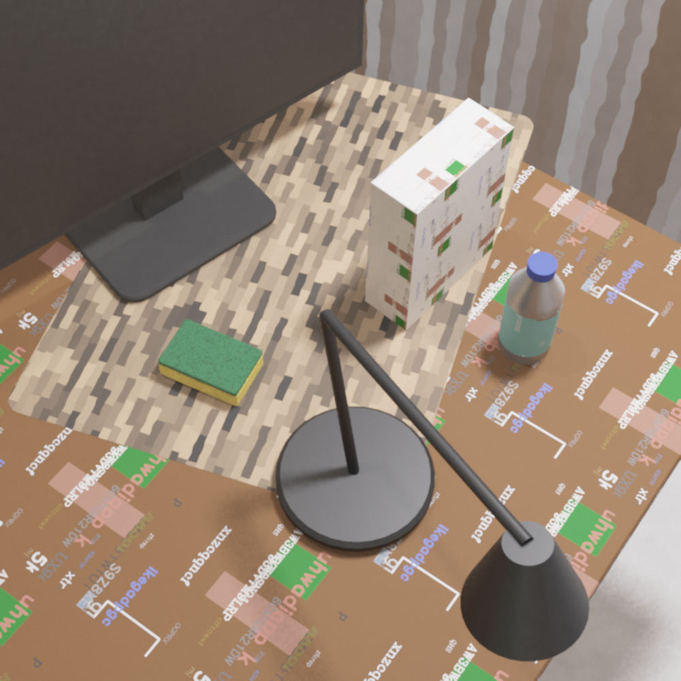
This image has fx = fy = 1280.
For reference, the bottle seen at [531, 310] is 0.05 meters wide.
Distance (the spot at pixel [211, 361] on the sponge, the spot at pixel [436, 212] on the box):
0.25 meters
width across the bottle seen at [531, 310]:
0.05 meters
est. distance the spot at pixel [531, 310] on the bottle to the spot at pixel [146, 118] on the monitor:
0.39 meters
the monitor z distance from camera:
1.17 meters
